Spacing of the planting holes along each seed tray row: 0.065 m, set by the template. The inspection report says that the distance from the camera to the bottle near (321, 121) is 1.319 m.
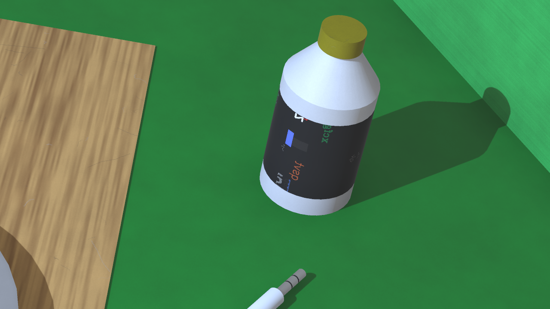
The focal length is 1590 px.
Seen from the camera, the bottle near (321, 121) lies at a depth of 1.319 m.
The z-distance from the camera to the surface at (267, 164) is 1.385 m.
